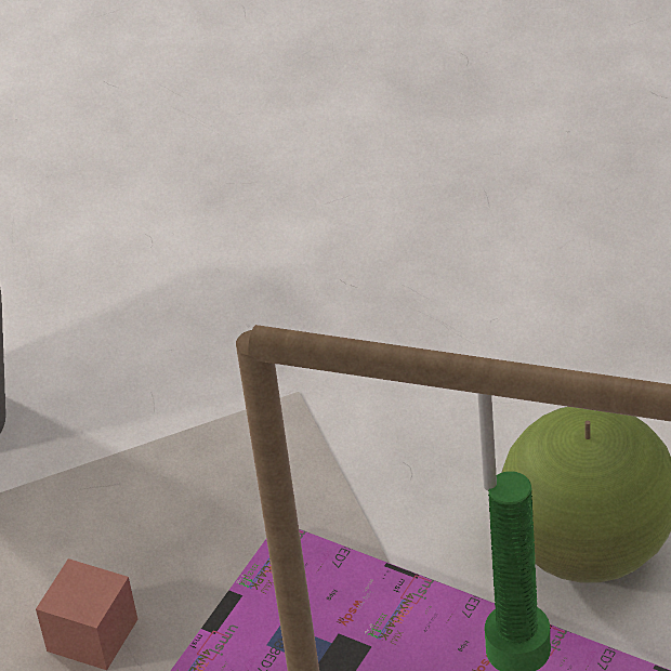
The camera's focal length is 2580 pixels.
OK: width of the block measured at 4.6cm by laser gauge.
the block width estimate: 4.6cm
